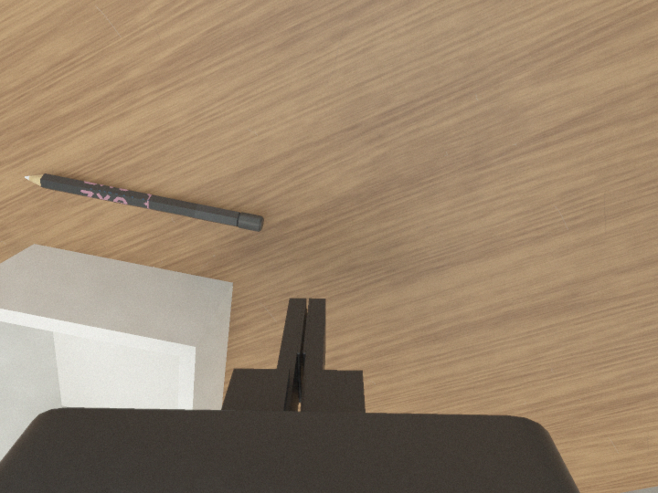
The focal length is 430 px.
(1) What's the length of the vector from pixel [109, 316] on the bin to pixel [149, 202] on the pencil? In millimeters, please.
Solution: 58
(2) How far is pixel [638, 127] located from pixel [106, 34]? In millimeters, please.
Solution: 240
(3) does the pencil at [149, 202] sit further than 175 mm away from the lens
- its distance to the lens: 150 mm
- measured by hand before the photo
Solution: no
